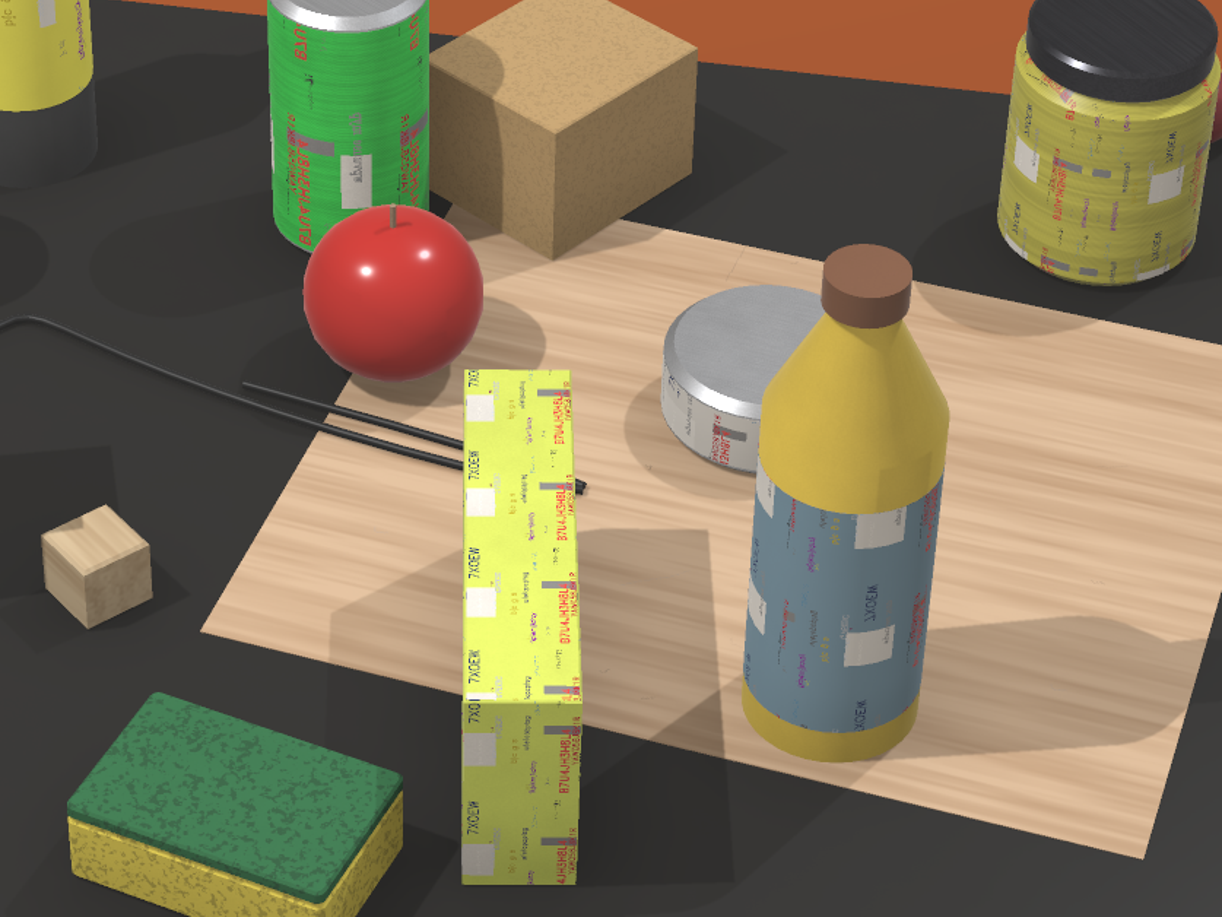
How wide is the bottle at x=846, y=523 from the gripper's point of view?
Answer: ~6 cm
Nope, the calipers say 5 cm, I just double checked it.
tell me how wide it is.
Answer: 5 cm
